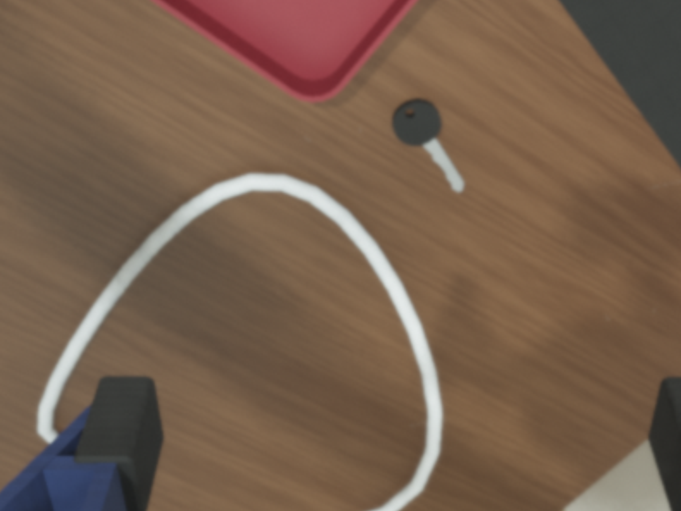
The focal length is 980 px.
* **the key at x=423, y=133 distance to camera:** 39.5 centimeters.
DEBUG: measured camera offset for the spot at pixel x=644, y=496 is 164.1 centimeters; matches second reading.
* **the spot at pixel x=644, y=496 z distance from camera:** 164.1 centimeters.
